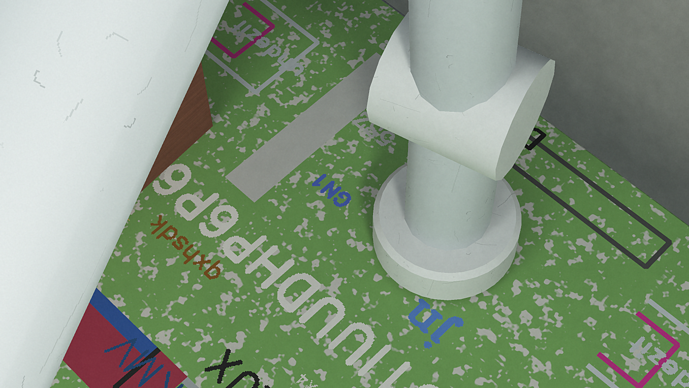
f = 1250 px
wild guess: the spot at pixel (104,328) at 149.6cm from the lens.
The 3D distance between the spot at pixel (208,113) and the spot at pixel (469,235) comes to 21.8cm.
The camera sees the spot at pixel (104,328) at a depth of 82.8cm.
